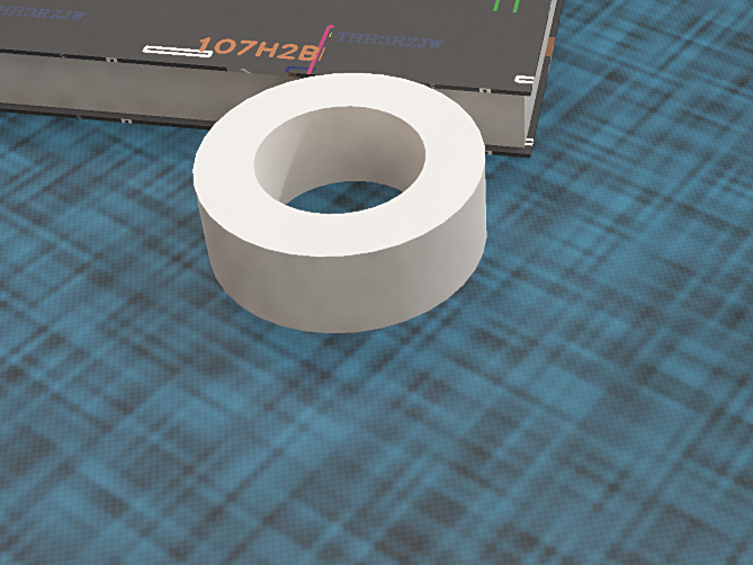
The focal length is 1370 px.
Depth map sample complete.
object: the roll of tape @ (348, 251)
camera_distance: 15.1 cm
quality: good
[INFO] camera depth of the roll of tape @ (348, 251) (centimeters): 15.1
